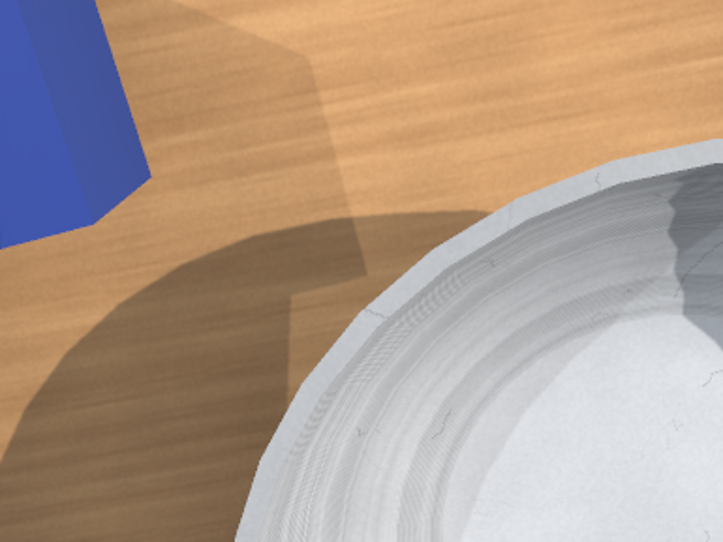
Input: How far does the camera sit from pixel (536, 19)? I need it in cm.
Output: Depth: 16 centimeters.
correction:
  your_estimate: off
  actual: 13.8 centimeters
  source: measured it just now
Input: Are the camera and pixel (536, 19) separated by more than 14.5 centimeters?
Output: no
